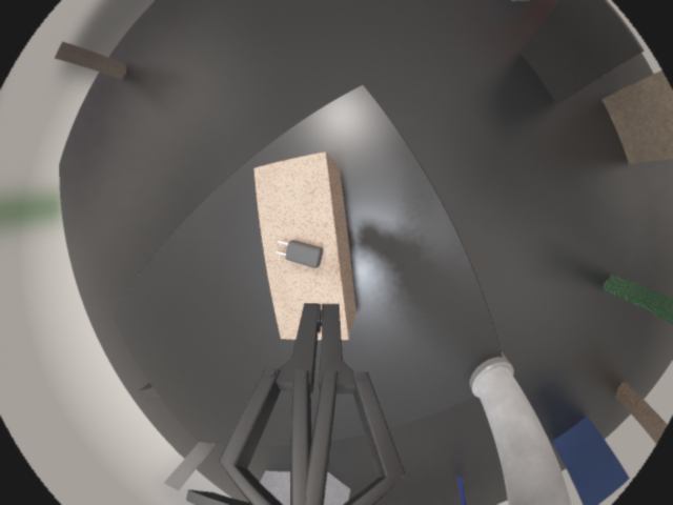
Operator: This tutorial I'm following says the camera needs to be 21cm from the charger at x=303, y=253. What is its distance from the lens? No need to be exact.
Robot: 25cm
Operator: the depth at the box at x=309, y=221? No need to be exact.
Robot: 27cm
